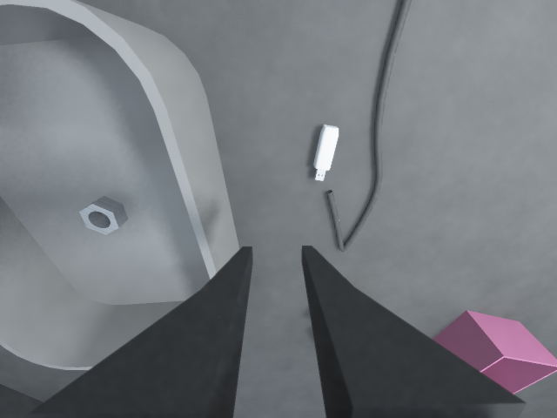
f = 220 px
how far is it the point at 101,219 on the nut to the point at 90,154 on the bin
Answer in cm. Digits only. 6.9
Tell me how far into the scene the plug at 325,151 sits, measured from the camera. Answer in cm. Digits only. 20
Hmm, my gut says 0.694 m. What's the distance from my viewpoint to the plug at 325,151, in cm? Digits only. 20
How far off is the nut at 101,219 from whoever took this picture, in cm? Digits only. 23.6
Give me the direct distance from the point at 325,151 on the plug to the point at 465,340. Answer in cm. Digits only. 36.4
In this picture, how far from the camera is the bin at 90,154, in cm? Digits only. 20.8
